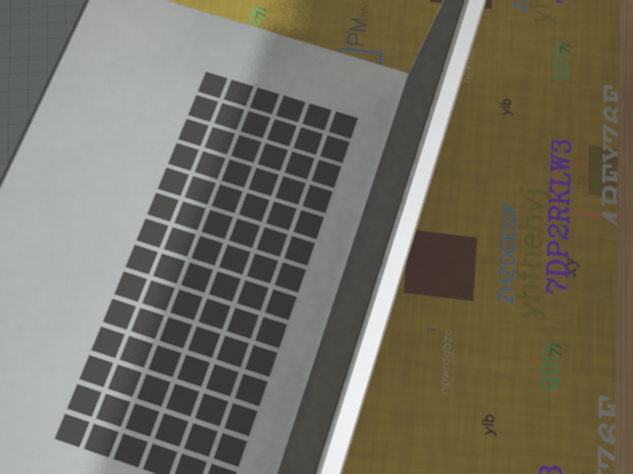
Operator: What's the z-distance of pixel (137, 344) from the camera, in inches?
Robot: Around 20.8 in
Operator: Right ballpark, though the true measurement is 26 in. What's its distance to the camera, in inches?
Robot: 26 in
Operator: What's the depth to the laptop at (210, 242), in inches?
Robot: Around 27 in
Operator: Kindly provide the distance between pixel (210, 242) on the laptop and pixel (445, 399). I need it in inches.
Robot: Around 8.9 in
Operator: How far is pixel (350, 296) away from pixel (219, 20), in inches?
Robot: Around 13.5 in
